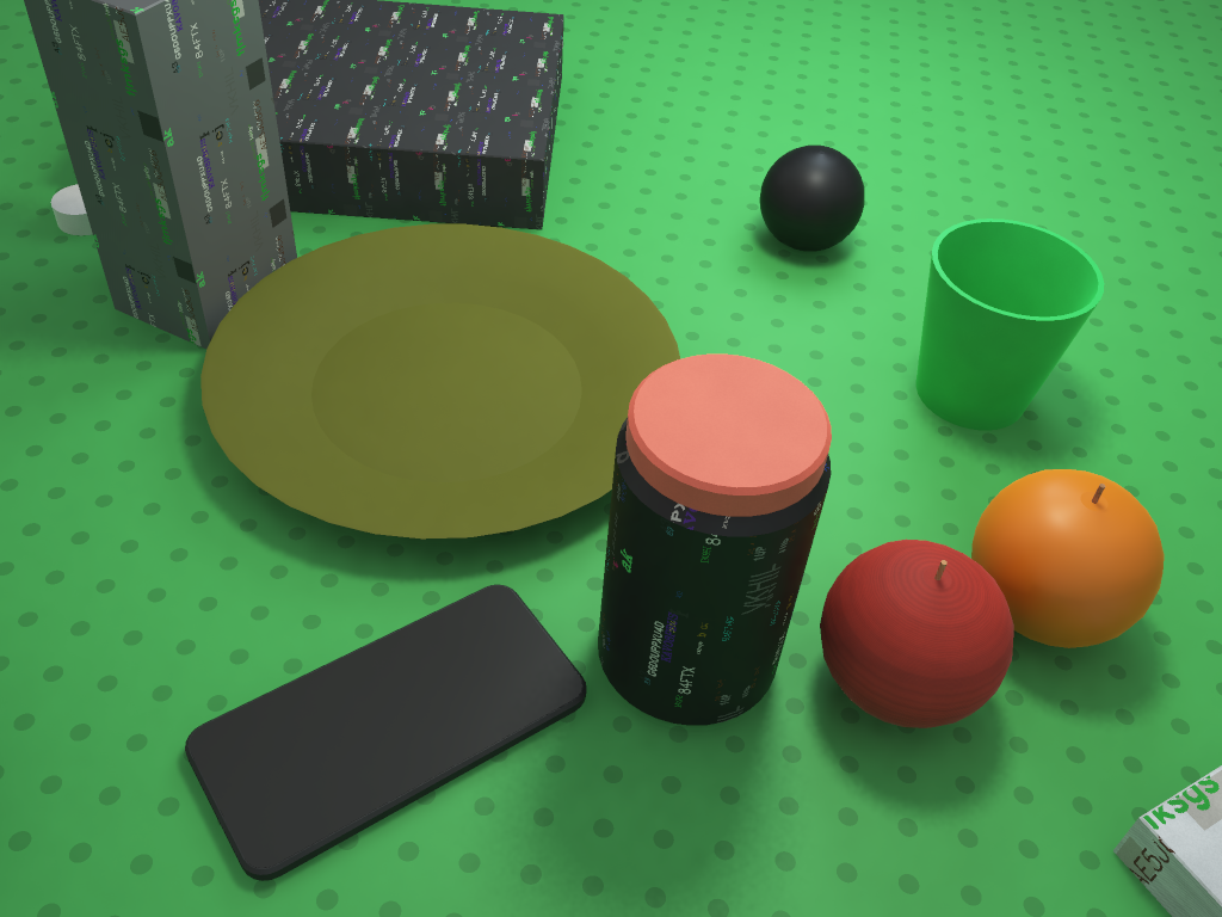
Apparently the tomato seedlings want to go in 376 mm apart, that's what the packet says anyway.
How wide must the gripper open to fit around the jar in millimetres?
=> 78 mm
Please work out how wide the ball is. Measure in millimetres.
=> 64 mm
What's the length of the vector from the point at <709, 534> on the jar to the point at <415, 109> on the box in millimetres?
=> 460 mm
